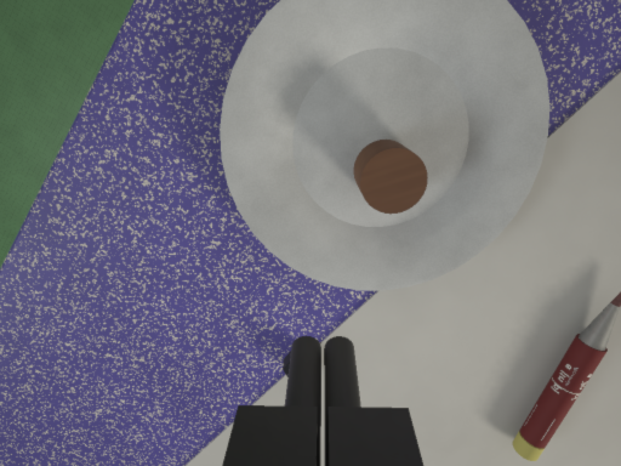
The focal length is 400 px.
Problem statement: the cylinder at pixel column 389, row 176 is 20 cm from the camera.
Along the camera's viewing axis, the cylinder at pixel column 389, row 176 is 20 cm out.
